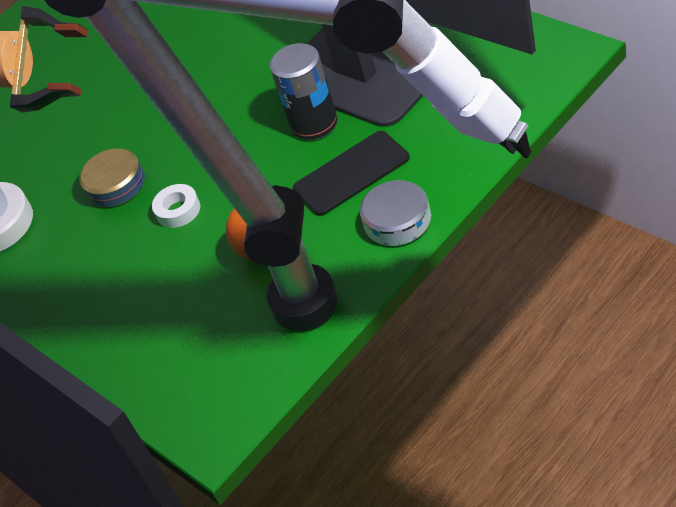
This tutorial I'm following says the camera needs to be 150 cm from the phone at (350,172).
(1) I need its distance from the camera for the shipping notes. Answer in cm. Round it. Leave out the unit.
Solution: 158
